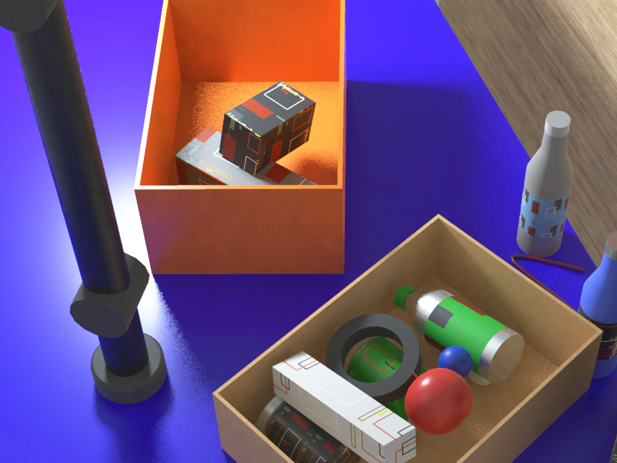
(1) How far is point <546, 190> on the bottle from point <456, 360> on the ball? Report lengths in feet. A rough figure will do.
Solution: 1 foot
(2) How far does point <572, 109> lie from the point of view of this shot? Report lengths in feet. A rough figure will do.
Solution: 8 feet
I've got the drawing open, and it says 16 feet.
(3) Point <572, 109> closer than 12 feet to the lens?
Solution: no
